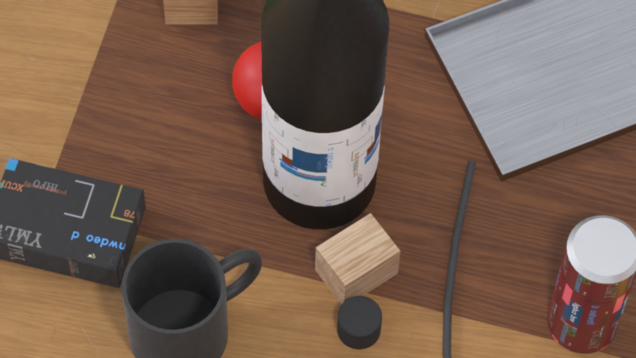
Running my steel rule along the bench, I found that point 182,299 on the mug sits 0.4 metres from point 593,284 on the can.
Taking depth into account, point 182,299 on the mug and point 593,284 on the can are 0.4 metres apart.
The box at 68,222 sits 2.1 metres from the camera.
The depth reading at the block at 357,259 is 2.1 metres.
